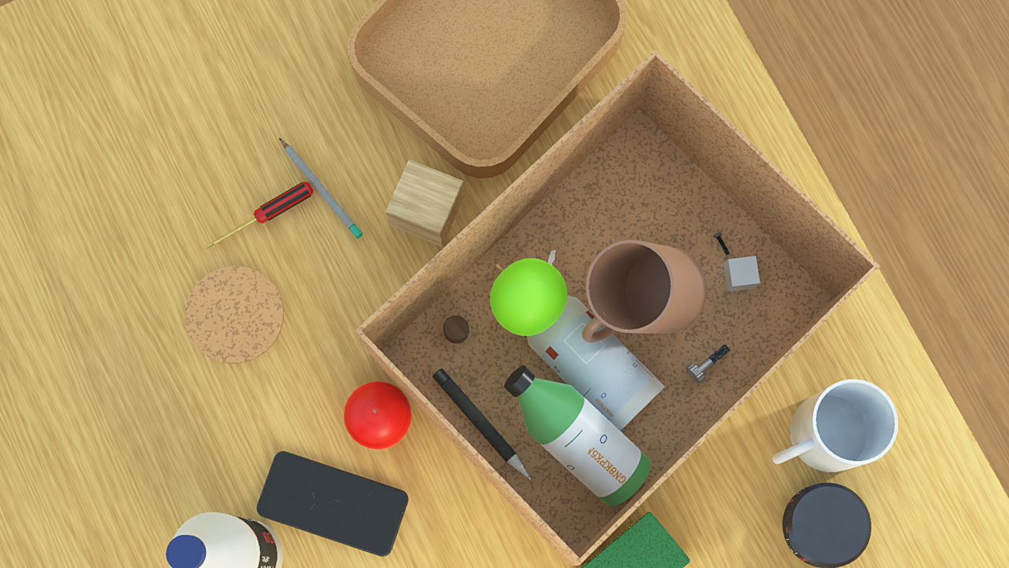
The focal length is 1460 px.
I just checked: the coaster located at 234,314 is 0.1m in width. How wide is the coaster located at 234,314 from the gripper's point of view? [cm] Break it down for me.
True size ≈ 10.0 cm, as given
No estimate is needed, so the answer is 10.0 cm.
